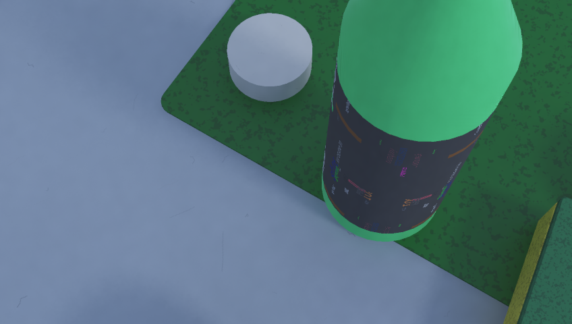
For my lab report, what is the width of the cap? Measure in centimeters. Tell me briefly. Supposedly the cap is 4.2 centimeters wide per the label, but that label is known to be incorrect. In reality, the cap is 5 centimetres wide.
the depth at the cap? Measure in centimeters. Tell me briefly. The cap is at a depth of 43 centimetres.
